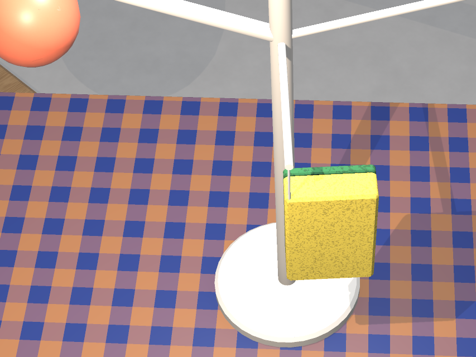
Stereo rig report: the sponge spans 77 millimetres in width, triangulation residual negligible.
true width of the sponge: 77 millimetres
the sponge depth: 1048 millimetres
